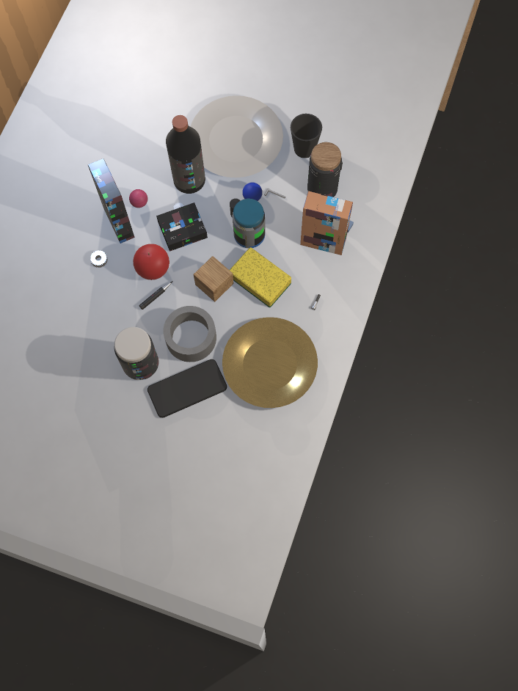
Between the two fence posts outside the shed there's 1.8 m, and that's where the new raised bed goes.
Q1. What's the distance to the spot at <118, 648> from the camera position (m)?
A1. 2.3 metres.

